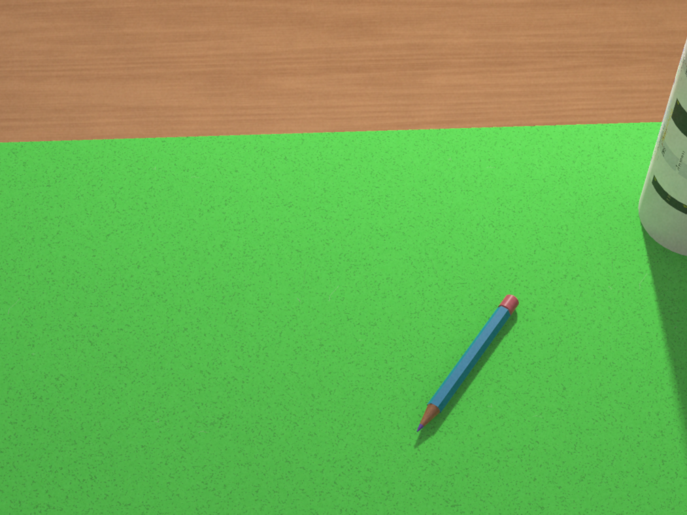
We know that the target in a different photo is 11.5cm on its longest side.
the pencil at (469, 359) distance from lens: 100.4cm.
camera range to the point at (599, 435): 98.4cm.
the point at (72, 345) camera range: 100.9cm.
